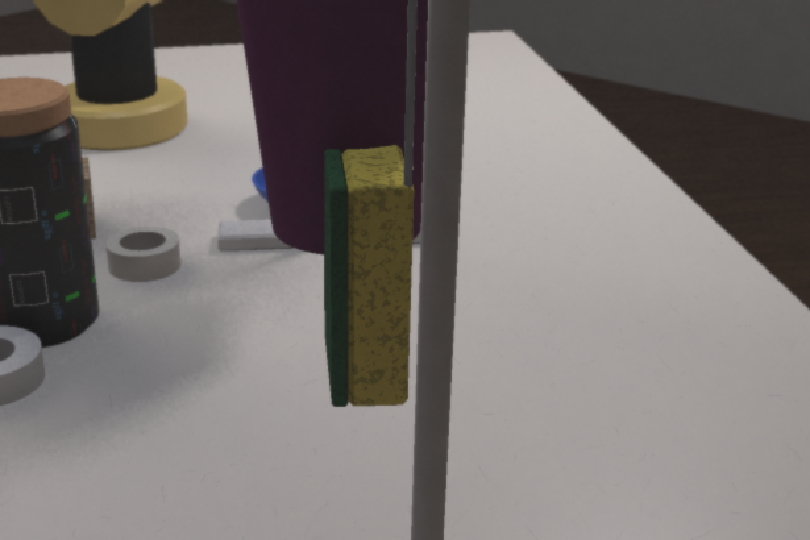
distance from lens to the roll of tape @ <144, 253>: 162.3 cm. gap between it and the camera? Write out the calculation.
Depth = 162.3 cm (as stated)
No estimate is needed, so the answer is 162.3 cm.
